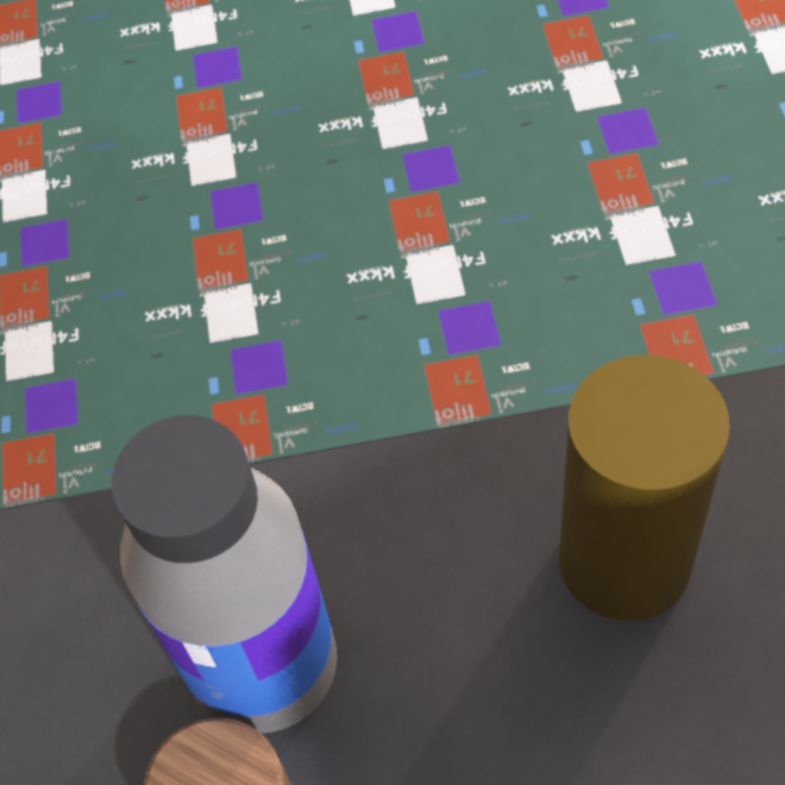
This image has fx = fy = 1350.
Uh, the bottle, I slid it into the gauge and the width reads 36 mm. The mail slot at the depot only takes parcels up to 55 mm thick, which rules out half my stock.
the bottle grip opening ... 36 mm
